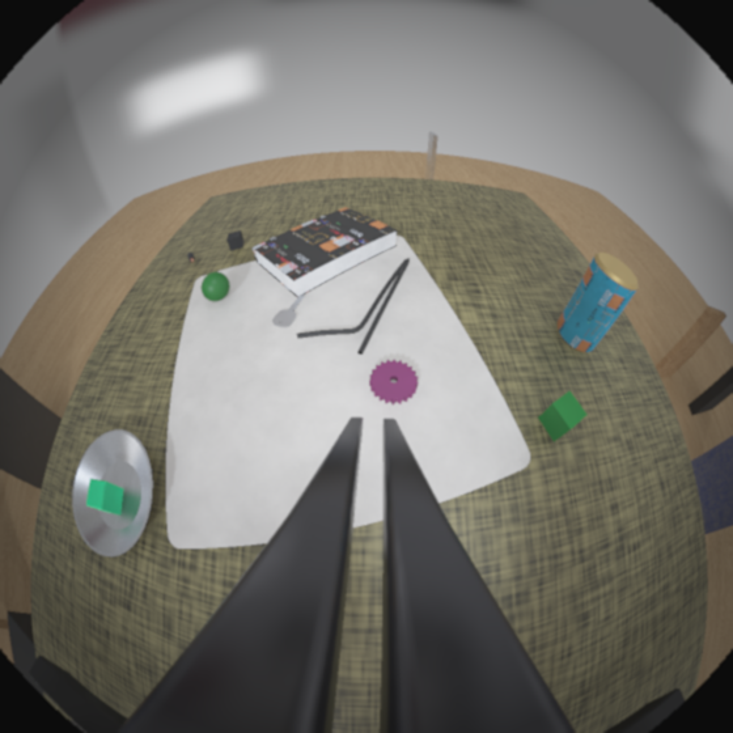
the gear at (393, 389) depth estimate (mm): 274
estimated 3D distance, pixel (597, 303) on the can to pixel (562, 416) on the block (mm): 145
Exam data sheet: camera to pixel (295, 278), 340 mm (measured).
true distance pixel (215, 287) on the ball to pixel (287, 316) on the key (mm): 113
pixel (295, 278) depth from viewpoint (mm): 340
